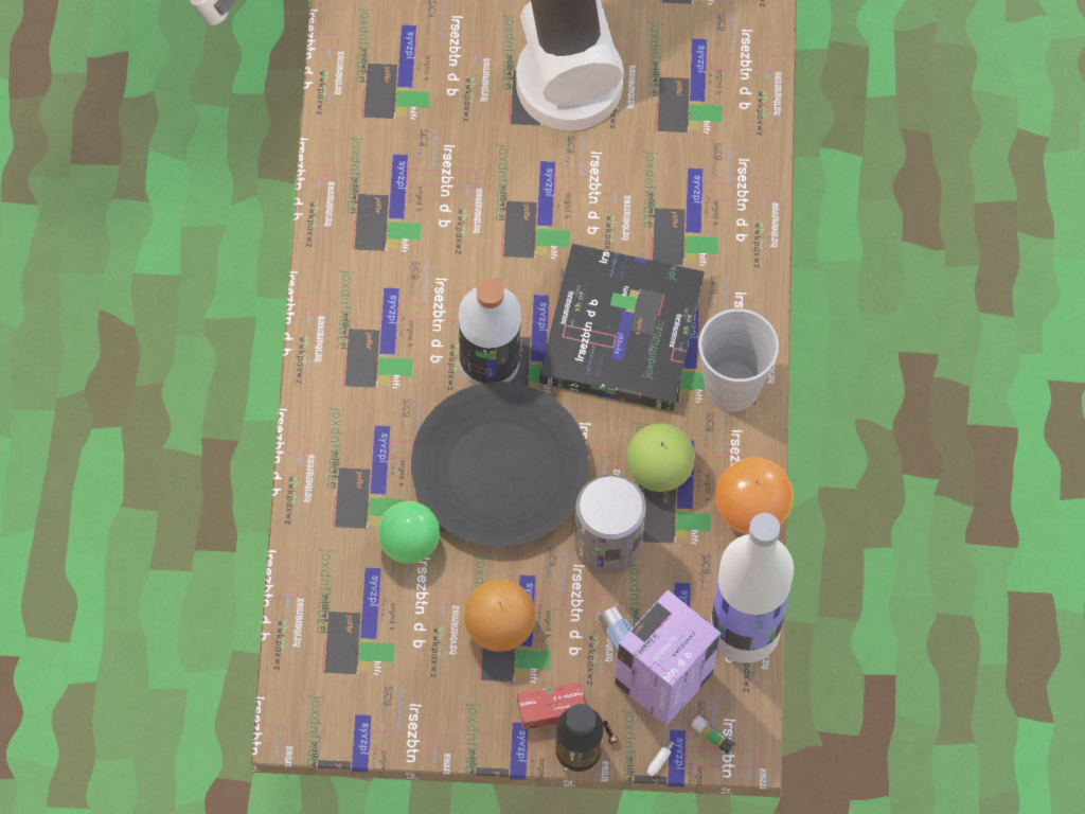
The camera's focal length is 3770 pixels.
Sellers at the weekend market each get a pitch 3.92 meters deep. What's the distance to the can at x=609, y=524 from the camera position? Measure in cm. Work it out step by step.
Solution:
Physical size ≈ 7.2 cm
Edges: (575, 521), (643, 526)
Size in the image = √((643 − 575)² + (526 − 521)²) = 68 px
Depth = focal length × physical size ÷ size in the image = 3770 × 7.2 ÷ 68 = 399.2 cm
